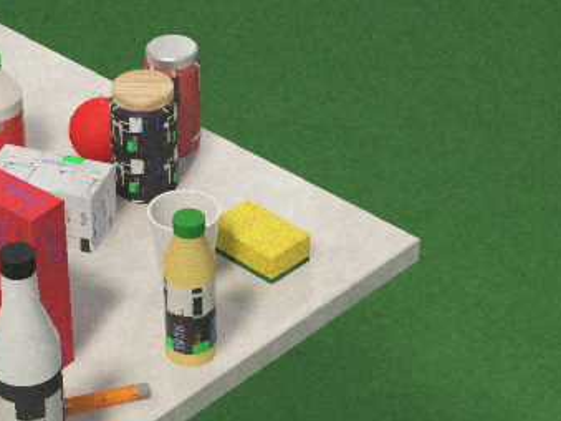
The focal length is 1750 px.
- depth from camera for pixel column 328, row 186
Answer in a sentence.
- I'd say 346 cm.
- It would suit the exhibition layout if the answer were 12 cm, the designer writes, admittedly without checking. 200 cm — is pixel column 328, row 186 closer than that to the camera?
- no
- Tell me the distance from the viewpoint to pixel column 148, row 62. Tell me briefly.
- Roughly 188 cm.
